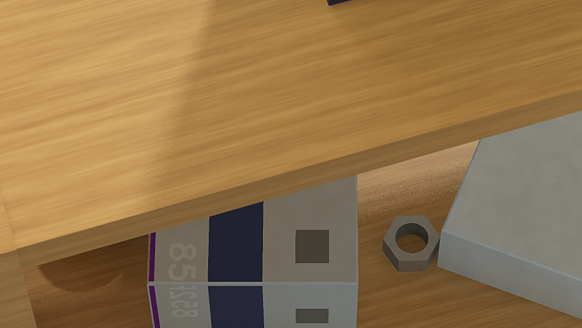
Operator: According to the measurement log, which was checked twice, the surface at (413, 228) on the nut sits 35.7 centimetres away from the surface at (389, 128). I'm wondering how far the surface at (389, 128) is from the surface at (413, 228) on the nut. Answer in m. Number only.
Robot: 0.357
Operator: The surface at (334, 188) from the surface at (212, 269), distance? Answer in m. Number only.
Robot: 0.074
